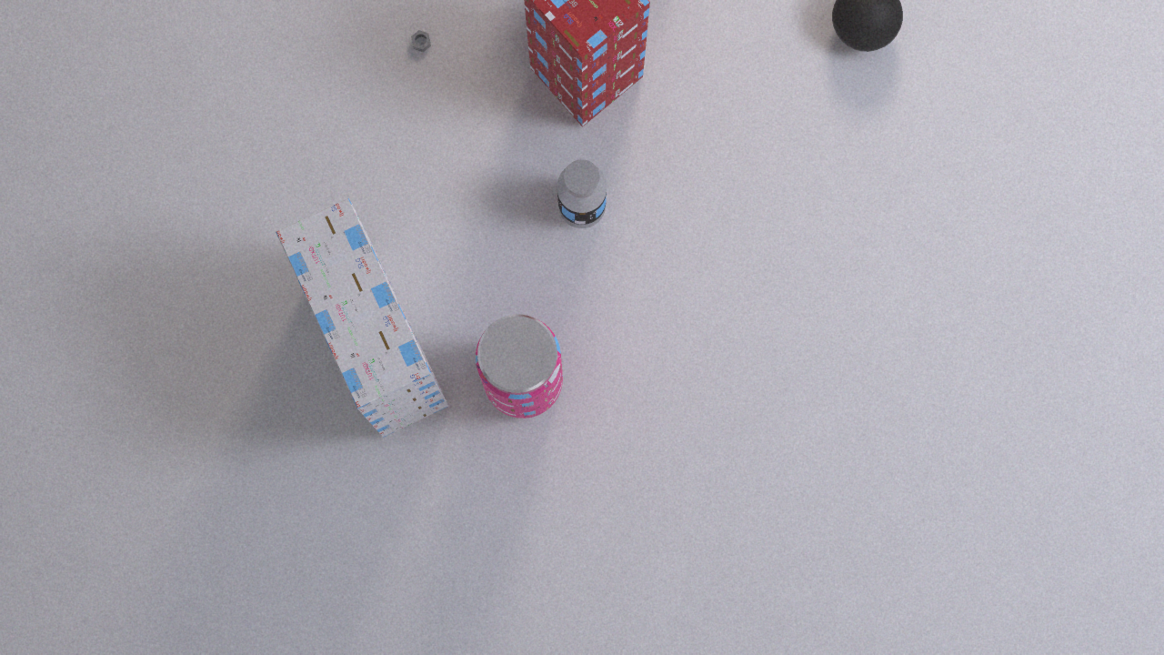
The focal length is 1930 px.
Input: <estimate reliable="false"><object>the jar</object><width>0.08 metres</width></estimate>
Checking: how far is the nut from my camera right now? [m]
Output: 1.74
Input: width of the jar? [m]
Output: 0.07
